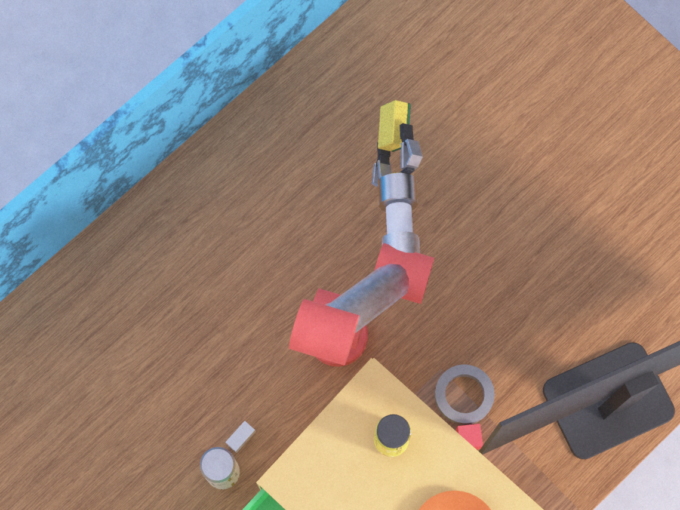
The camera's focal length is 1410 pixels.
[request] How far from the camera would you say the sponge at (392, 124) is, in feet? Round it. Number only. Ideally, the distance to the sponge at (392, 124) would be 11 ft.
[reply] 9
